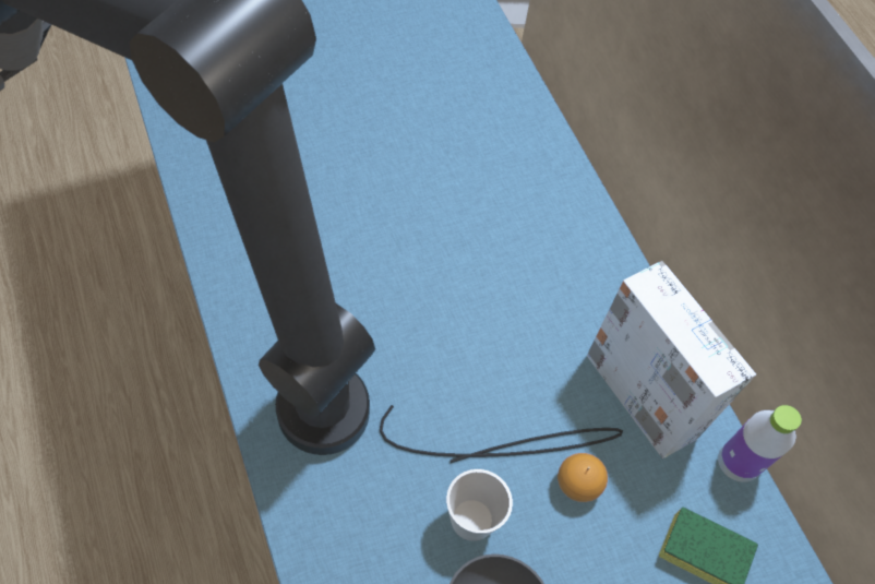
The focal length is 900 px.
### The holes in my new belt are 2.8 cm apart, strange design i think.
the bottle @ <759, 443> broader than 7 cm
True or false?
false

